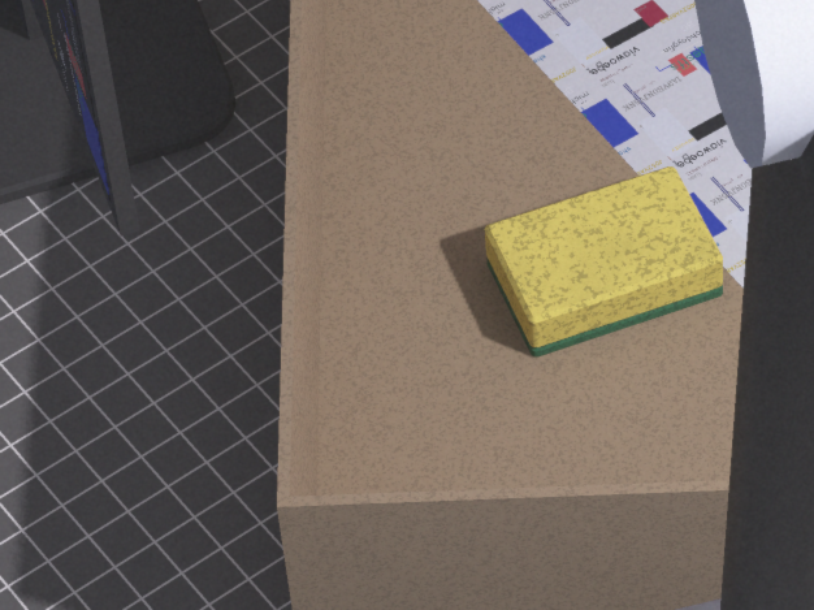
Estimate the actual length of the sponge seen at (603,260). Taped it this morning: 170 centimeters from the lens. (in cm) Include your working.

Depth ≈ 170.0 cm (as stated)
Edges: (503, 294), (706, 227)
Apparent size = sqrt((706 - 503)^2 + (294 - 227)^2) = 214 px
Focal length ≈ 4000 px
True size = depth * apparent size / focal length = 170.0 * 214 / 4000 = 9.1 cm
